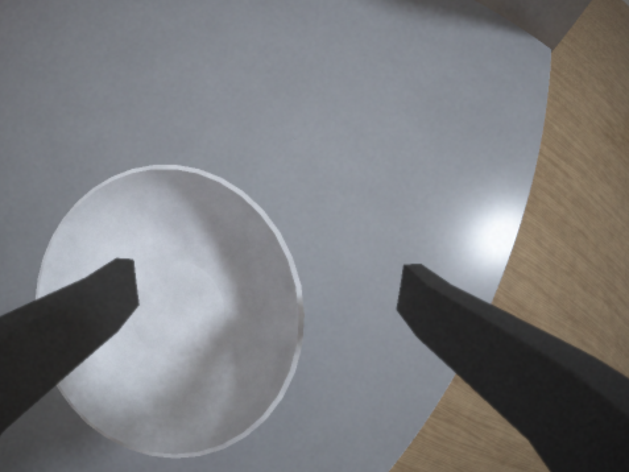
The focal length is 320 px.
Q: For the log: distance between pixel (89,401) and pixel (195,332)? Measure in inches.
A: 3.8in
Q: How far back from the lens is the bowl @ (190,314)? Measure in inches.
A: 8.7in
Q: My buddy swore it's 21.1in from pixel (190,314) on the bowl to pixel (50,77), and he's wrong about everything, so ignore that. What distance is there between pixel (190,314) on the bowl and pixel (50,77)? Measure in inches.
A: 13.5in
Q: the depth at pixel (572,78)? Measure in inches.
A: 54.3in
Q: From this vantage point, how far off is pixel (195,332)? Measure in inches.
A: 8.6in
